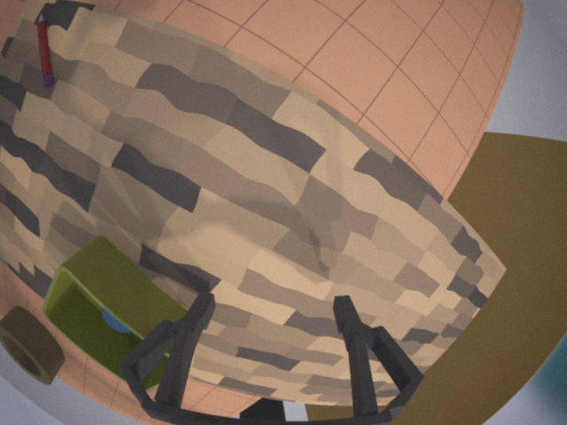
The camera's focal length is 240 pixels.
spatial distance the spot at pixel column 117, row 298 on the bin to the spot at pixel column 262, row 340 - 13.2 centimetres
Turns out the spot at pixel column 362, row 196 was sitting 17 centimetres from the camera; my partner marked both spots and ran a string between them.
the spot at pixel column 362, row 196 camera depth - 17 centimetres
